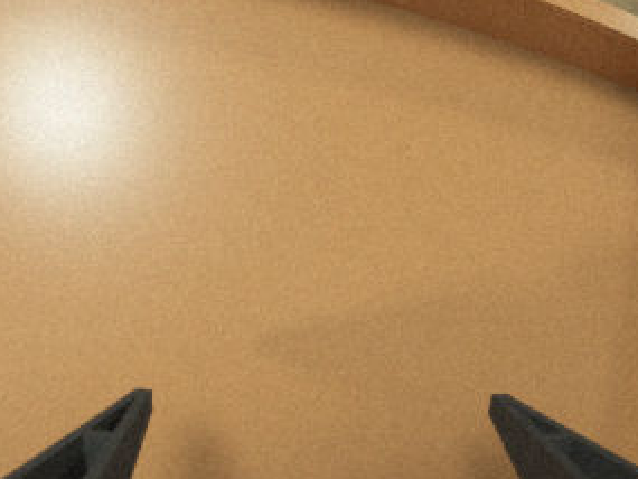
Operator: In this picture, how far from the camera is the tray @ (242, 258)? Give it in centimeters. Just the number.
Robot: 14
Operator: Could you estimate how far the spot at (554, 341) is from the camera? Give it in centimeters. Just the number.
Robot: 15.4
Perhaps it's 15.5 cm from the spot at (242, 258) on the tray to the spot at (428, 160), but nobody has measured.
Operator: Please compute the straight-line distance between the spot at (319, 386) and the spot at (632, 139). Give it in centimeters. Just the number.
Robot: 11.9
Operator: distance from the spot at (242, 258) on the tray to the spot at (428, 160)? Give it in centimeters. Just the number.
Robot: 5.4
